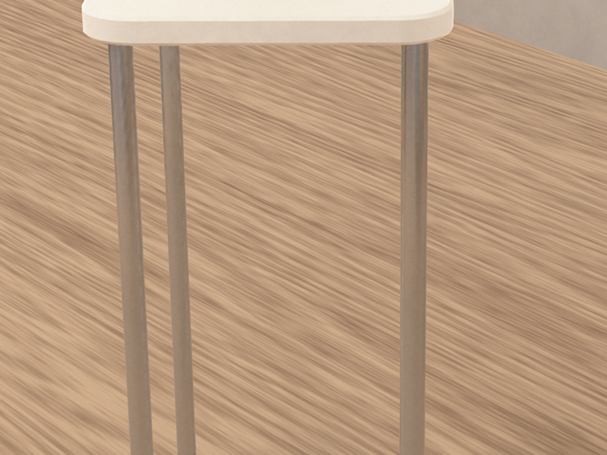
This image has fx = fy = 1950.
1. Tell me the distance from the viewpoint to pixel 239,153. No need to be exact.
101 cm
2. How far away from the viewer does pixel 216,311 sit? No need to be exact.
83 cm
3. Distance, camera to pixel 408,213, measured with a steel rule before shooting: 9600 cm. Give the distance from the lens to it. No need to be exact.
9600 cm can't be right. It looks like about 54 cm.
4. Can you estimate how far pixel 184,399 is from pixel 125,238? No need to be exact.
16 cm
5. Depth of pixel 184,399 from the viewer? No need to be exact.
69 cm
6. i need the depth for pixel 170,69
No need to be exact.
64 cm
